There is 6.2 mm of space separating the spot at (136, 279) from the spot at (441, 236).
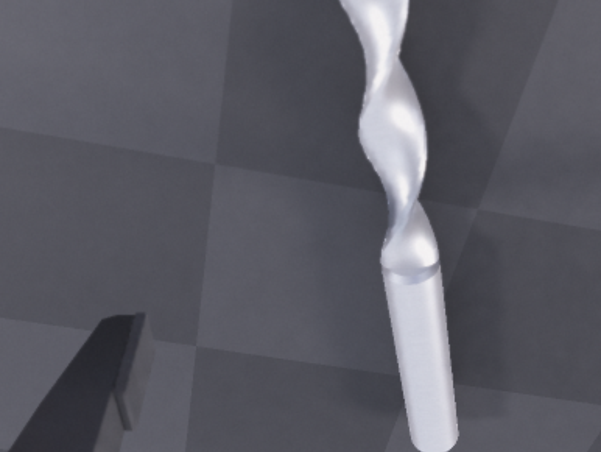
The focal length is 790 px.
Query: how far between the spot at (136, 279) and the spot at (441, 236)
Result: About 6.2 cm, going by the photo. Is 6.2 mm a typo?
